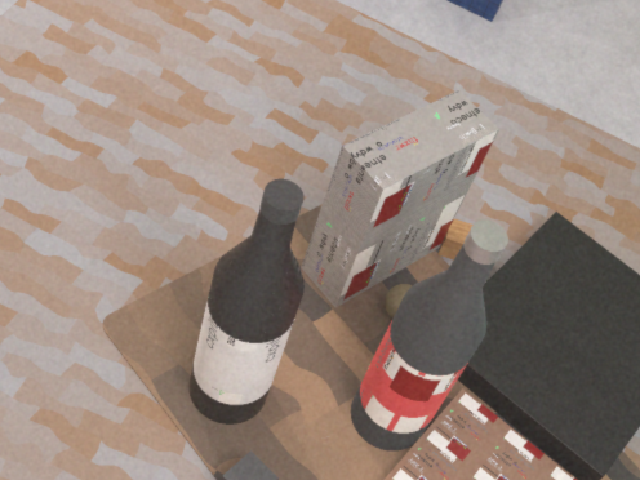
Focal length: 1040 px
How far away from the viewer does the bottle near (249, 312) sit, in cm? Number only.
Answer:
83.3
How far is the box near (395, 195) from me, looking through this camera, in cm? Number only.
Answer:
96
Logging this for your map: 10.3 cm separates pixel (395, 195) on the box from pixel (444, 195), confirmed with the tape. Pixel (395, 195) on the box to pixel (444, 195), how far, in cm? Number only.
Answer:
10.3
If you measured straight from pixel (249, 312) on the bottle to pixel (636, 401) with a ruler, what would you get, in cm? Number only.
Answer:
45.2
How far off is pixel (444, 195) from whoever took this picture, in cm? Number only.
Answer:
104.6
